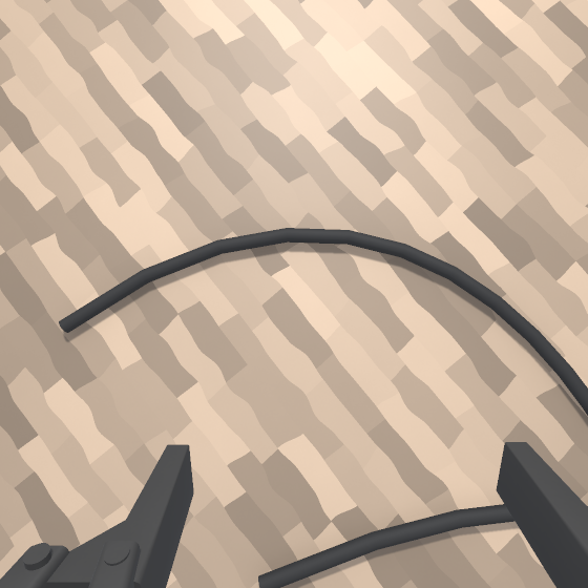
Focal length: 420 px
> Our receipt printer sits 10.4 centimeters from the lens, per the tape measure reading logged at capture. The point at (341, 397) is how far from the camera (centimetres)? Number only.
18.7
